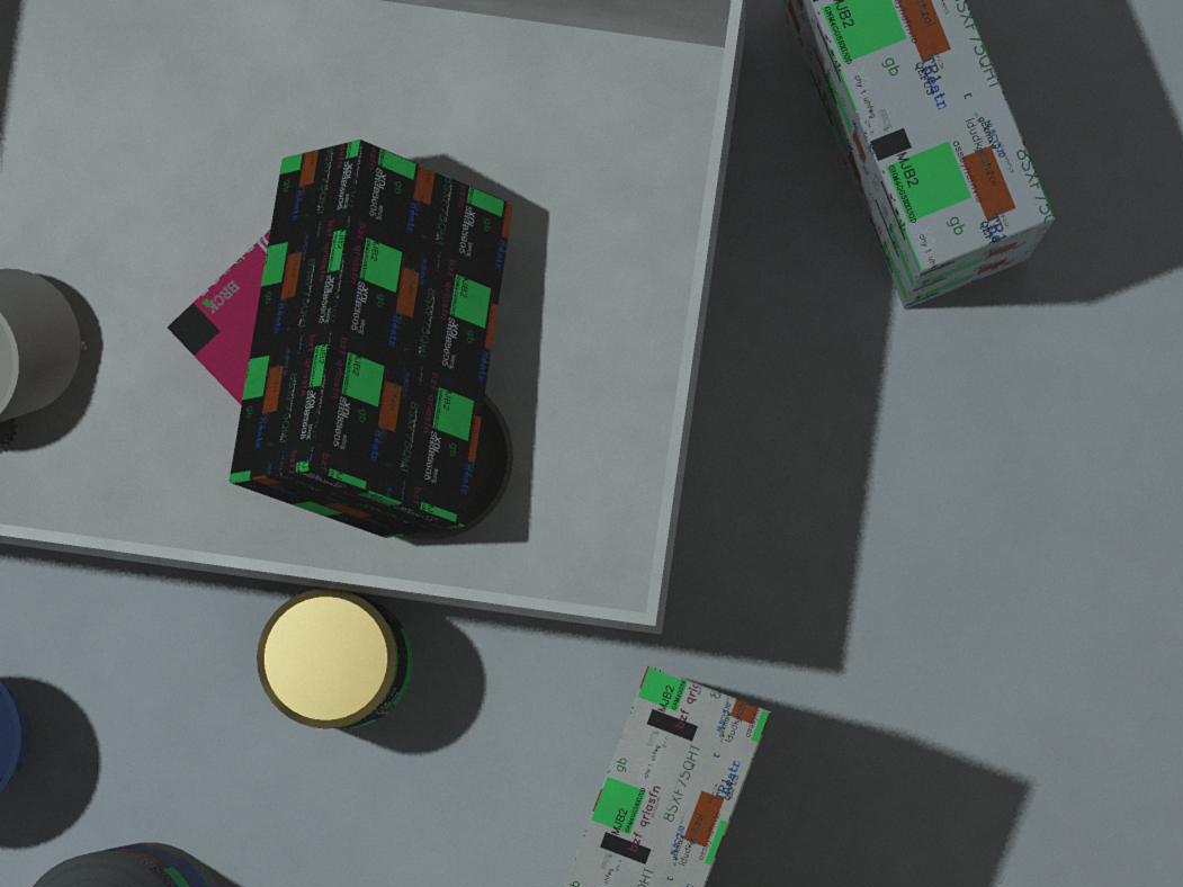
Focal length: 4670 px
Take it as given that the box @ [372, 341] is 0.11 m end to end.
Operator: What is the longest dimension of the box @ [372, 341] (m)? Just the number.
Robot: 0.11
